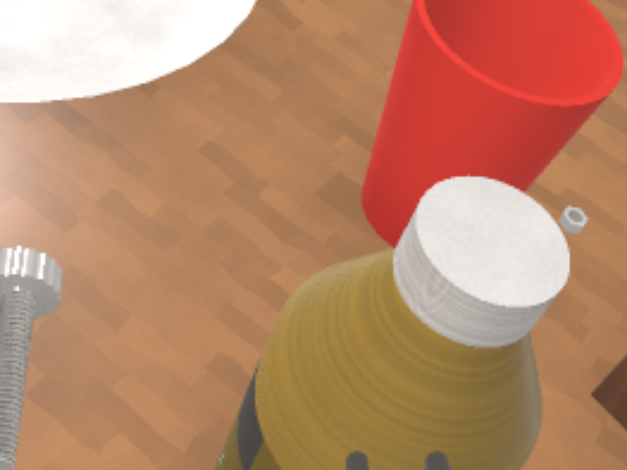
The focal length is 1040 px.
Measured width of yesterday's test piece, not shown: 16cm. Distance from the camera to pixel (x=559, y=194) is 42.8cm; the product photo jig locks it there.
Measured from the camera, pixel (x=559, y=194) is 42.8cm away.
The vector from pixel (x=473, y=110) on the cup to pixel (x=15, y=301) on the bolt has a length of 14.9cm.
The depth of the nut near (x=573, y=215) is 41.9cm.
